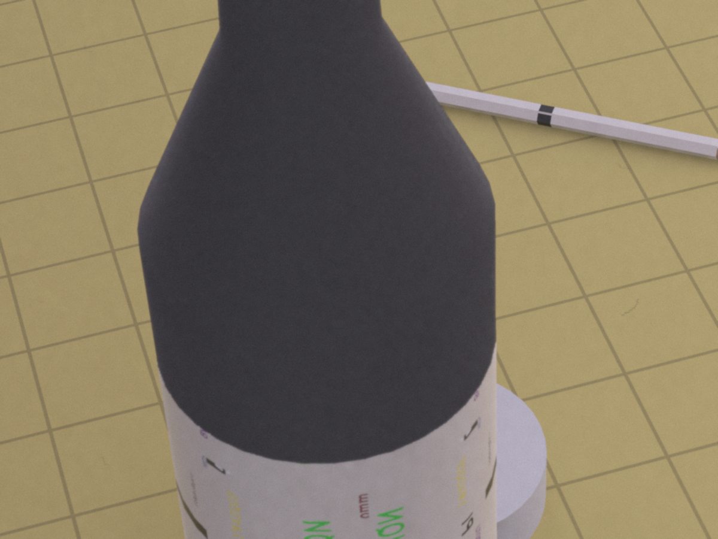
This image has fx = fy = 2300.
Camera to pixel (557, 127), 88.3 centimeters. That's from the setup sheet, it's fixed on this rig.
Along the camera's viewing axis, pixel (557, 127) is 88.3 centimeters out.
